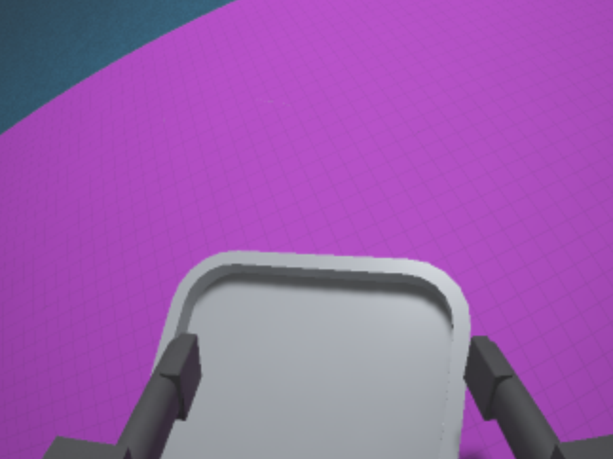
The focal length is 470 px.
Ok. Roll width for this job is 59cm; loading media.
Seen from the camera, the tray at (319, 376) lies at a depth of 22cm.
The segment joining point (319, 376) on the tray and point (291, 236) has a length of 8cm.
